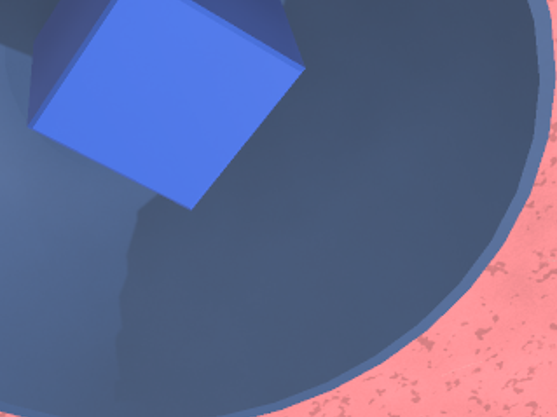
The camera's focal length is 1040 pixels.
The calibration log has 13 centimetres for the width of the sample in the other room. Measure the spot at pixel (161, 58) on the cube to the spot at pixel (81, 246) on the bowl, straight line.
Roughly 7.5 centimetres
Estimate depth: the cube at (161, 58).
Roughly 18.7 centimetres
